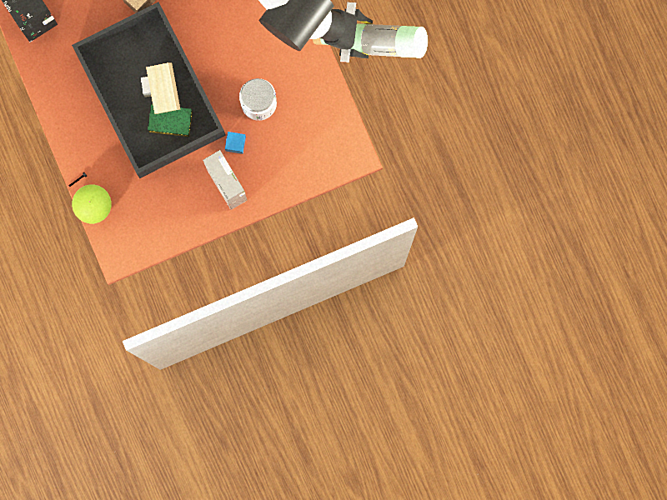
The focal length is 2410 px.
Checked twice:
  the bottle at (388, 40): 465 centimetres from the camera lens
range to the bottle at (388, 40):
465 centimetres.
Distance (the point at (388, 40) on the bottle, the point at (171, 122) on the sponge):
57 centimetres.
